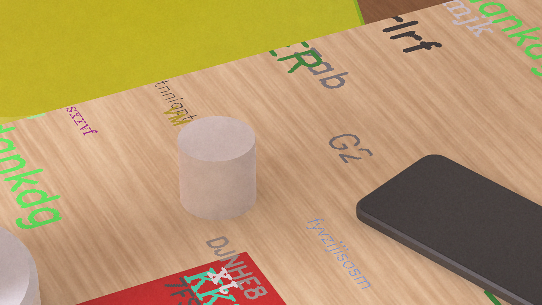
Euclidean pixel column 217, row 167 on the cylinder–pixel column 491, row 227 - 15.8 cm.
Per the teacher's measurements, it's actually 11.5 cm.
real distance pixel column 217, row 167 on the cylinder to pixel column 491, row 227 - 11.5 cm.
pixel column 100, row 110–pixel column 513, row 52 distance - 19.6 cm.
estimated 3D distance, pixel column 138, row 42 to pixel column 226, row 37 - 7 cm.
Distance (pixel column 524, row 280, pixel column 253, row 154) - 12.4 cm.
